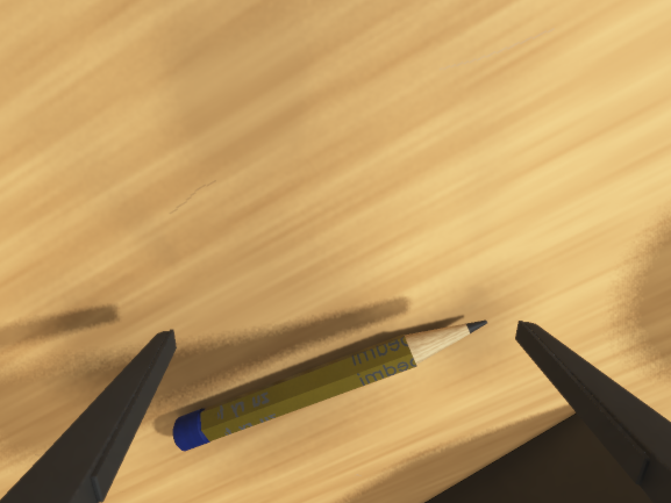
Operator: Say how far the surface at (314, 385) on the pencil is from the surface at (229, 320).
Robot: 0.034 metres.
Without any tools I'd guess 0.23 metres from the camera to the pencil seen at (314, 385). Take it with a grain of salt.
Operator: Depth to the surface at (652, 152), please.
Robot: 0.113 metres.
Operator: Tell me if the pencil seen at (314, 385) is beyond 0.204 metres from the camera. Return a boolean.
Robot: False
